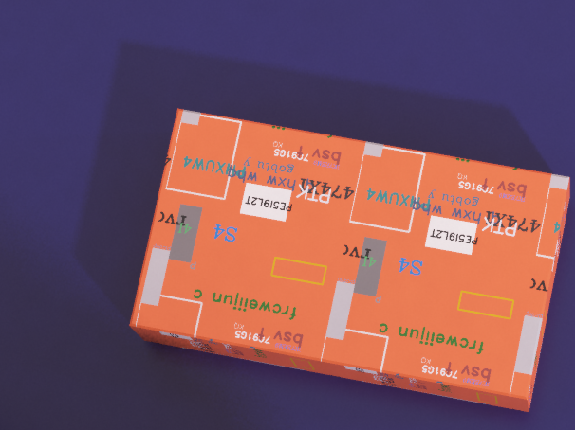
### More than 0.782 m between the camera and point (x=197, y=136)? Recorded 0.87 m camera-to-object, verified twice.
yes

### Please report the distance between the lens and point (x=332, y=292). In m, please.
around 0.852 m

